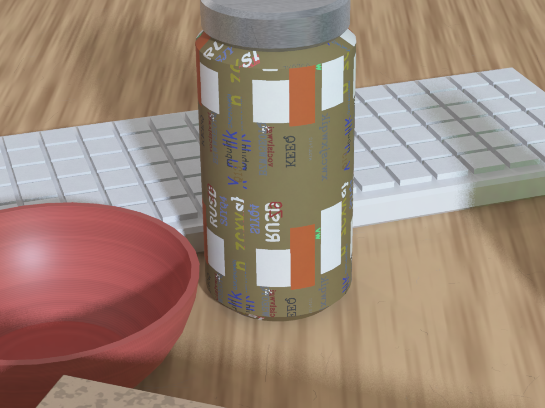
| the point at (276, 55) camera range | 18.3 in |
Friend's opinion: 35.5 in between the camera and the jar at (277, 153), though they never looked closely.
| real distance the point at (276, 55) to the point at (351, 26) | 14.8 in |
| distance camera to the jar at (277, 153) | 18.9 in |
